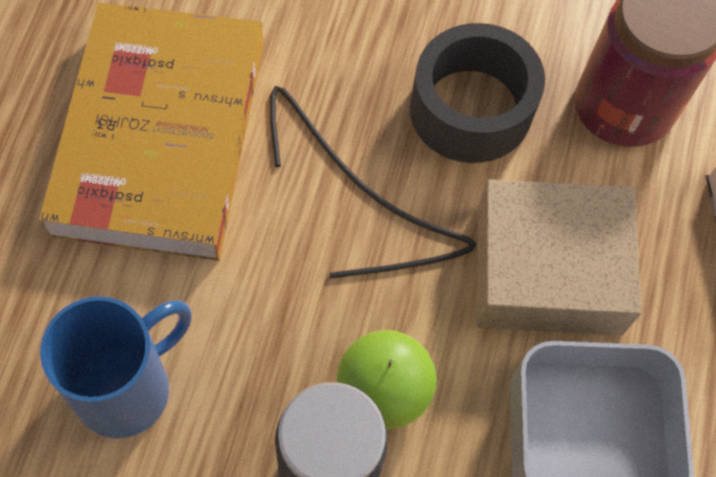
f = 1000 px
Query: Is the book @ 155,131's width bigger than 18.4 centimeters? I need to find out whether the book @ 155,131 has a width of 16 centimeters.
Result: no
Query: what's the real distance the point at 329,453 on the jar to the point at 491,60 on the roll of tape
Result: 40.7 centimeters
